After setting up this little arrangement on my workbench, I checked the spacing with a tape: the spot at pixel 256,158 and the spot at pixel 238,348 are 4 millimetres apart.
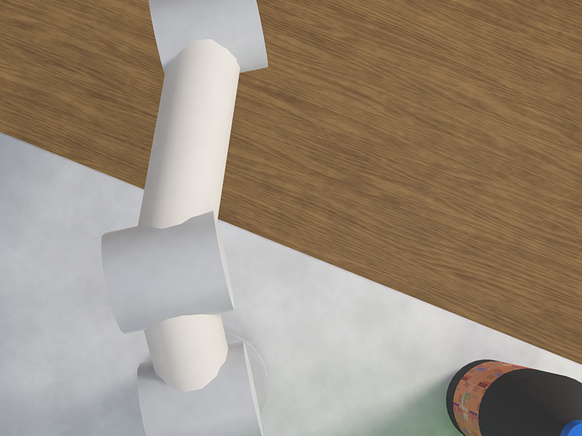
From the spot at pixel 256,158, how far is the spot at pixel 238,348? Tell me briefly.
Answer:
About 1166 millimetres, going by the photo. Is 4 millimetres a typo?
